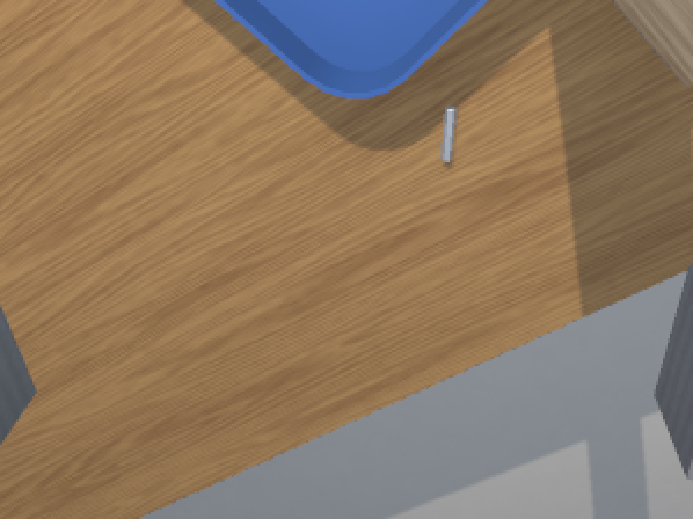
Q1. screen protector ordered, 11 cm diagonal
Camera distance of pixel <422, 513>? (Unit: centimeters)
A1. The camera is separated from pixel <422, 513> by 175 cm.

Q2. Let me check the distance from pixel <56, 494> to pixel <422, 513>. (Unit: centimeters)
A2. Going straight from pixel <56, 494> to pixel <422, 513> covers 124.9 cm.

